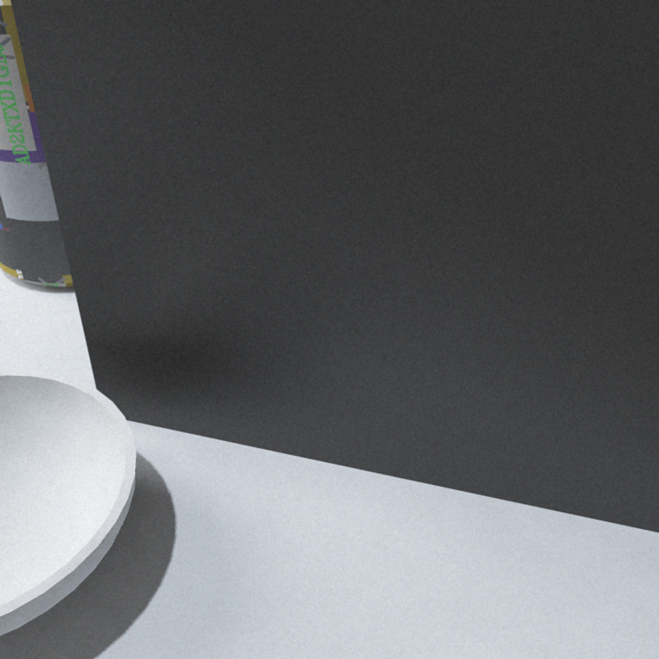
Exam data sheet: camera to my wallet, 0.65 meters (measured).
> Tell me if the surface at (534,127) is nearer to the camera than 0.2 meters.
Yes
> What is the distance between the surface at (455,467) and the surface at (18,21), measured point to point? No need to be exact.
Straight-line distance, the surface at (455,467) to the surface at (18,21): 0.19 meters.
